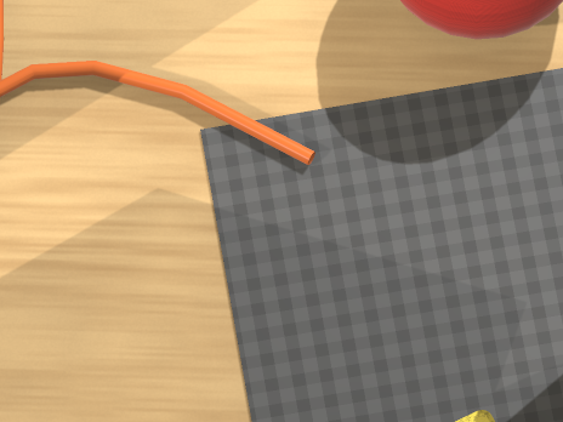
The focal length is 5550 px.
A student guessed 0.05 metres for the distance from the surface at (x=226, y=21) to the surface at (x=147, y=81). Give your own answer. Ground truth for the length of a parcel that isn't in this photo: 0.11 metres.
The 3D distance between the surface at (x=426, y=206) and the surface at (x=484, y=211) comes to 0.02 metres.
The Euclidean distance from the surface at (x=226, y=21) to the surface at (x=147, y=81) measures 0.04 metres.
